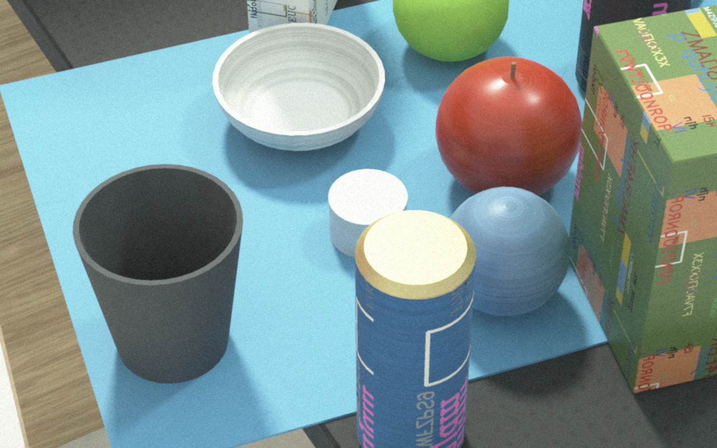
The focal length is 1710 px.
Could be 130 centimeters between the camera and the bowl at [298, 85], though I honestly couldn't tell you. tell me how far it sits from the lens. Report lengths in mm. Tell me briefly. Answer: That's 1022 mm.
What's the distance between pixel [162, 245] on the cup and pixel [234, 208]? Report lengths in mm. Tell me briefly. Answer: roughly 65 mm
